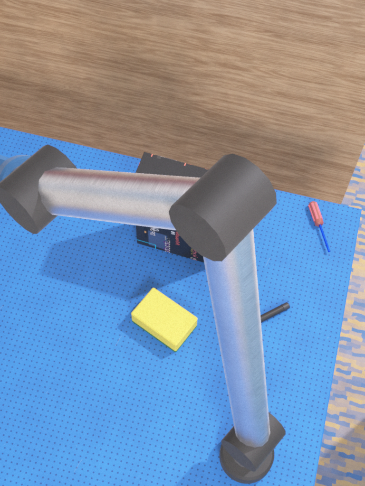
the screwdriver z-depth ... 1.43 m
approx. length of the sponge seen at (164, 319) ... 0.1 m
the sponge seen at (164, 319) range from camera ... 1.3 m
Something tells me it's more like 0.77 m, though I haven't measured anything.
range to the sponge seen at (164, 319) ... 1.3 m
